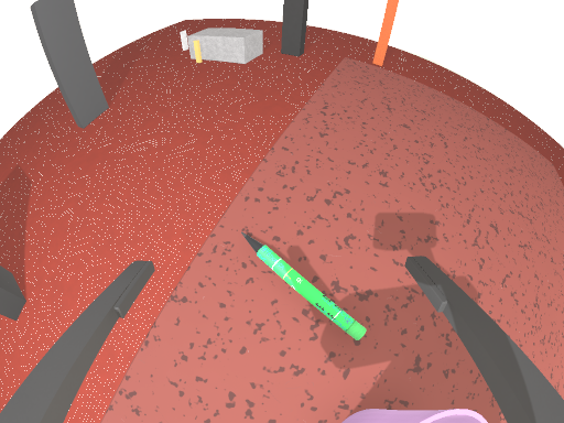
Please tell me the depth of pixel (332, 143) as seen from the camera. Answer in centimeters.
31 centimetres.
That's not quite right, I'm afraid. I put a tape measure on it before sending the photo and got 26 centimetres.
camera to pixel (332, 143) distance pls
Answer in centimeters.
26 centimetres.
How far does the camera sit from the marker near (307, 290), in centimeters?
15.7 centimetres.
